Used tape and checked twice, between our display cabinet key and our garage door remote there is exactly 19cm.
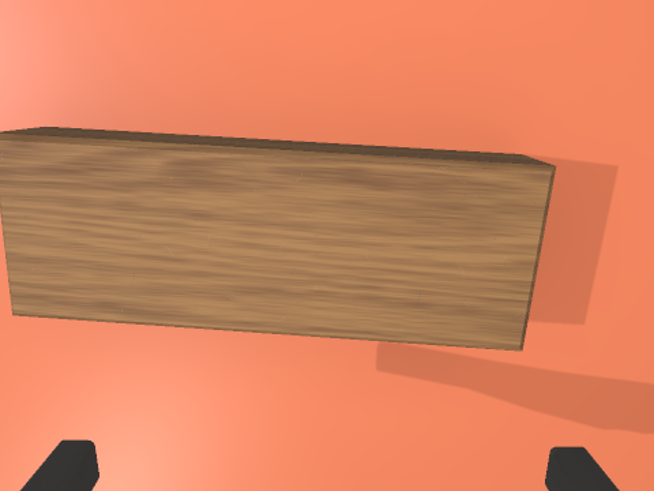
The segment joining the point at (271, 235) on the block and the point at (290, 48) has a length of 5.3cm.
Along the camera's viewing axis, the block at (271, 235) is 12.7cm out.
